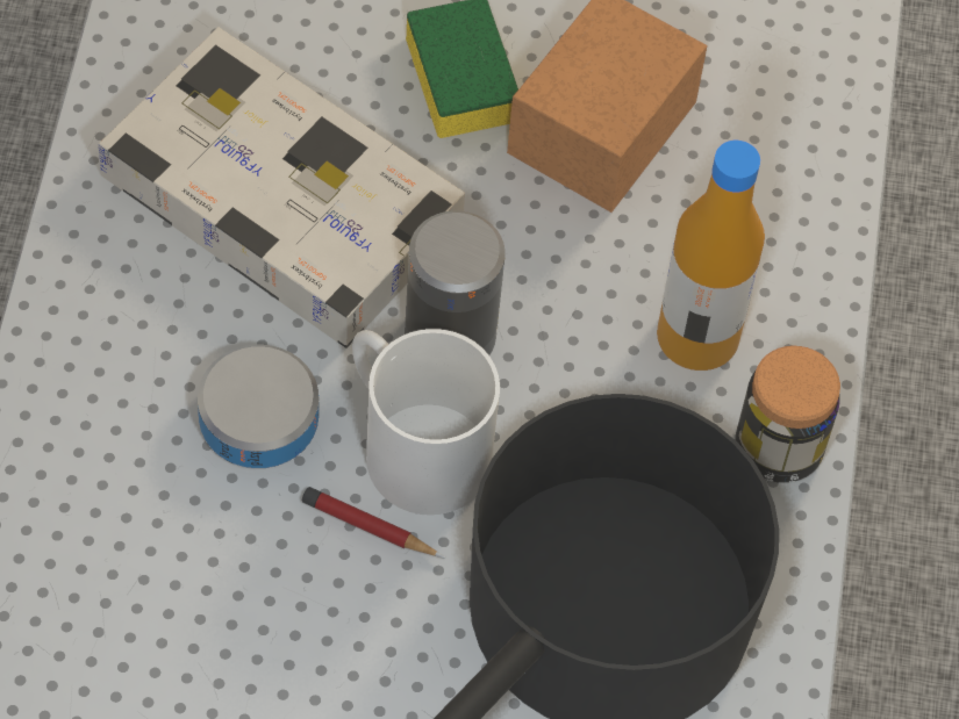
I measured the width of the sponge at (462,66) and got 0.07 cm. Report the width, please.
0.07 cm can't be right. It looks like about 0.07 metres.
